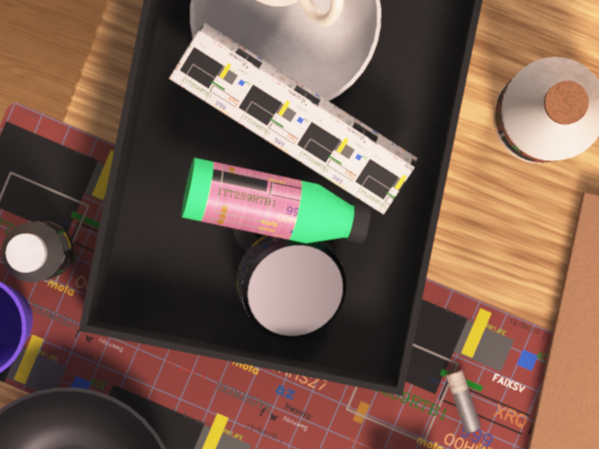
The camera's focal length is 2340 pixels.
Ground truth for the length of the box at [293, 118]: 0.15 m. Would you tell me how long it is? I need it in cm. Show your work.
True size = 15.0 cm (as stated)
There's nothing to calculate: the length is 15.0 cm.
